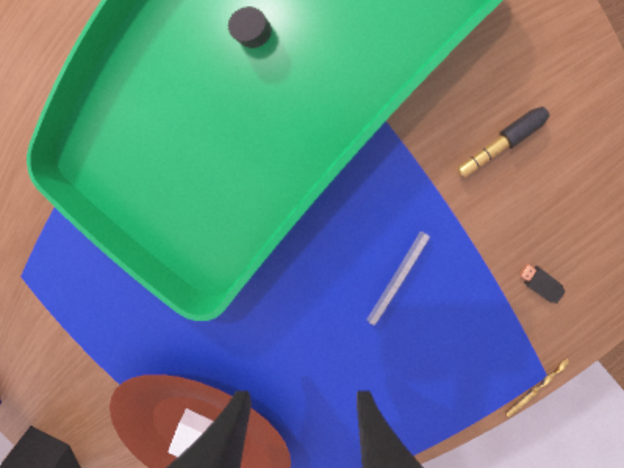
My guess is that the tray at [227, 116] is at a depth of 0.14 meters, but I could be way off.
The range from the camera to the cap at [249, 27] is 0.13 meters.
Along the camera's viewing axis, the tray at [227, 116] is 0.156 meters out.
